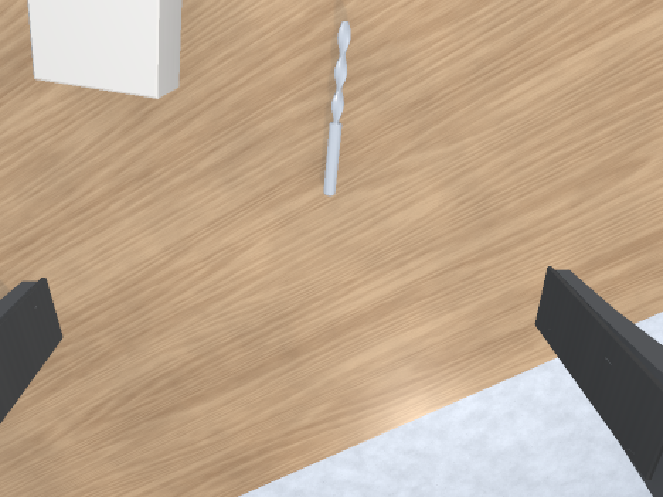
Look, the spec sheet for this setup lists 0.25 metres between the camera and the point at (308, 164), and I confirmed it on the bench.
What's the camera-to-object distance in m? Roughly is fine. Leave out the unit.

0.25

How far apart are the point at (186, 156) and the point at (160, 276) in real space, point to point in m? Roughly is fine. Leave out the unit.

0.07

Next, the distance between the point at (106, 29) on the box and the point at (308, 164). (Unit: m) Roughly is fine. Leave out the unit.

0.11

